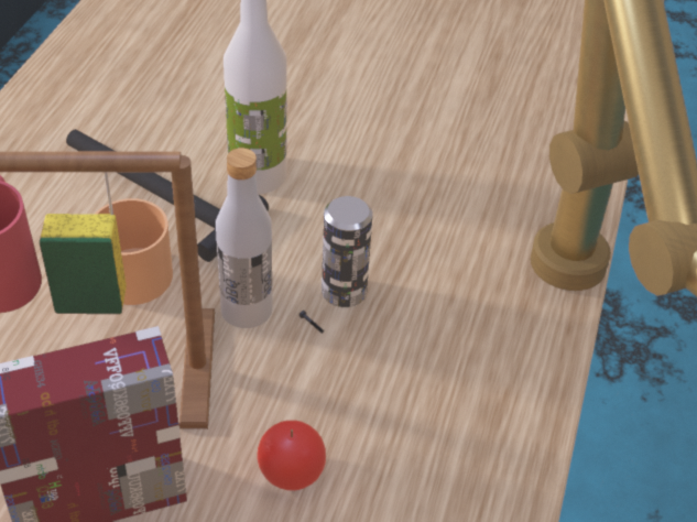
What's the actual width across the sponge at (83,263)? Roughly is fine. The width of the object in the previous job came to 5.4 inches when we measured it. 3 inches
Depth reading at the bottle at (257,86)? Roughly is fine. 51 inches
